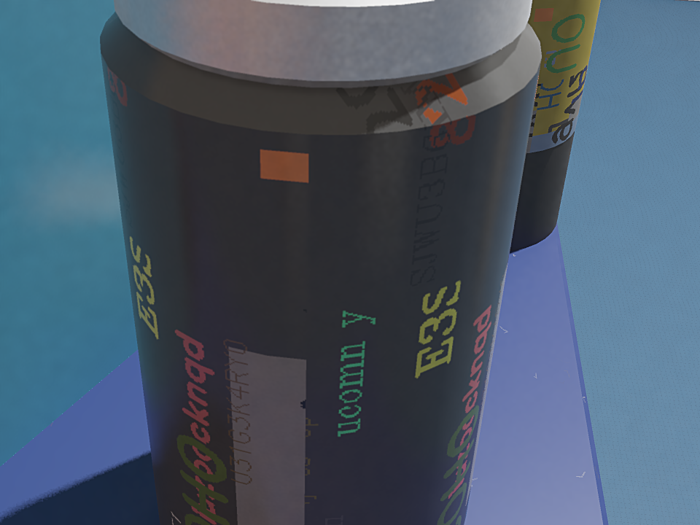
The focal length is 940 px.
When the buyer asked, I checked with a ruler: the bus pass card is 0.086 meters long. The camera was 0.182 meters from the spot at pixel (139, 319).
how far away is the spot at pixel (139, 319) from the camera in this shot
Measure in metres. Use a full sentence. The z-distance from the camera to the spot at pixel (139, 319) is 0.182 meters.
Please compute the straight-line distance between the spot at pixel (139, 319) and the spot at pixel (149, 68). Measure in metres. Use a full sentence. Taking depth into account, the spot at pixel (139, 319) and the spot at pixel (149, 68) are 0.056 meters apart.
